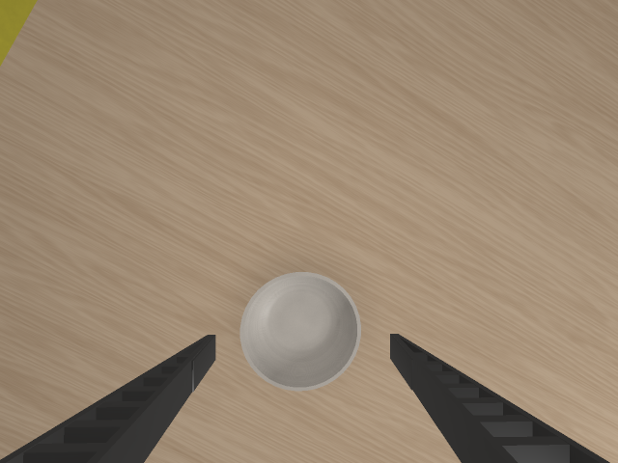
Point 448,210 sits 21.3cm from the camera.
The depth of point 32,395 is 19.9cm.
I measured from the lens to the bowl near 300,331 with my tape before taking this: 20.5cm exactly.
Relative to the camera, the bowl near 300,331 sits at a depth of 20.5cm.
